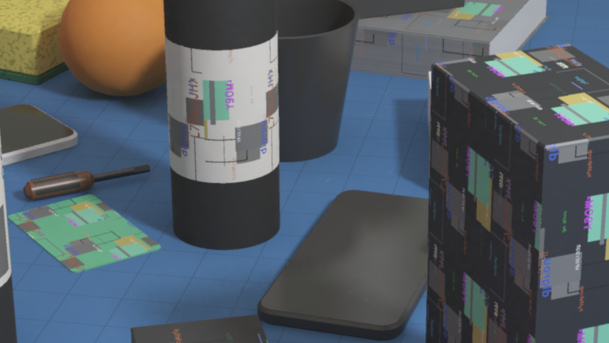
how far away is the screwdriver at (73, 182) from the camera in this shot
Roughly 100.5 cm
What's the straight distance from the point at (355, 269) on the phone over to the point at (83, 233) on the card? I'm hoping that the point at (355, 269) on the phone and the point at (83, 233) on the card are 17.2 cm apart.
Roughly 16.2 cm
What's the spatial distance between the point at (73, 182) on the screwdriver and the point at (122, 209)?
Roughly 3.7 cm
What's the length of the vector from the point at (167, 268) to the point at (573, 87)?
Roughly 30.8 cm
